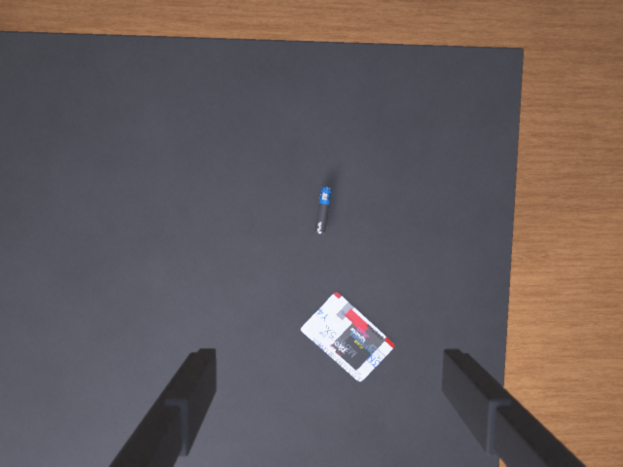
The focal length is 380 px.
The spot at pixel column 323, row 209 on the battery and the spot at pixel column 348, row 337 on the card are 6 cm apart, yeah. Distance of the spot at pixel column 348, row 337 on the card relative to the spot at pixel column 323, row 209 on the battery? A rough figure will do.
Straight line: 6 cm.
